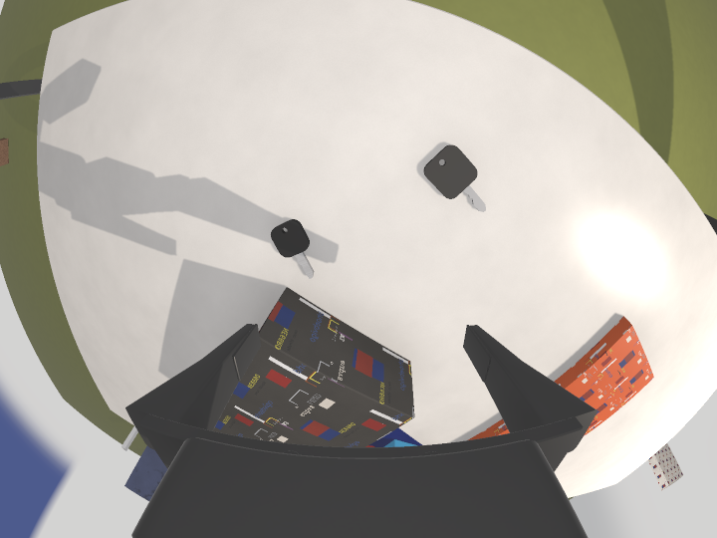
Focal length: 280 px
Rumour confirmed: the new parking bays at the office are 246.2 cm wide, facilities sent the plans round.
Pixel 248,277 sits 20 cm from the camera.
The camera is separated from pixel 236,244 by 18.9 cm.
